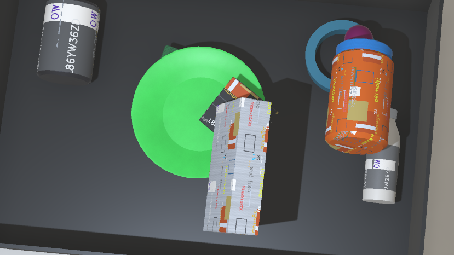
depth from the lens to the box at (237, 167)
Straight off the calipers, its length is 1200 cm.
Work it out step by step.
1200 cm can't be right, so I'll go by the picture.
Physical size: about 16.7 cm
Edge pixels: (230, 233), (244, 97)
Apparent size = sqrt((244 - 230)^2 + (233 - 97)^2) = 137 px
Focal length: about 930 px
Depth = focal length * physical size / apparent size = 930 * 16.7 / 137 = 113.4 cm
